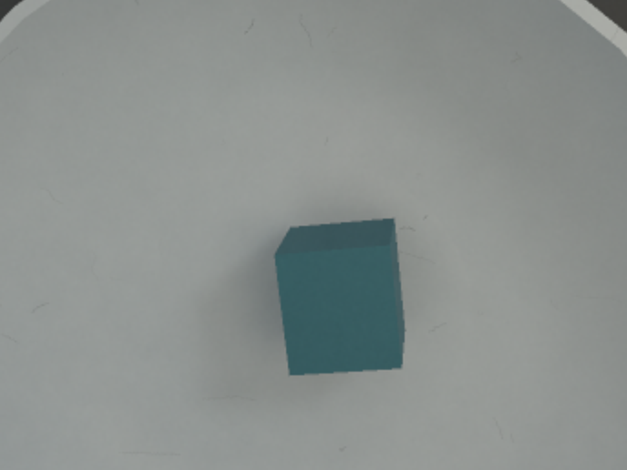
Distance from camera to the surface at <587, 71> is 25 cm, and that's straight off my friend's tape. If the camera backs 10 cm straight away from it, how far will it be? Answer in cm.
35 cm.
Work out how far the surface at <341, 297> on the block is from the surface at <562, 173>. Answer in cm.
6.4 cm.
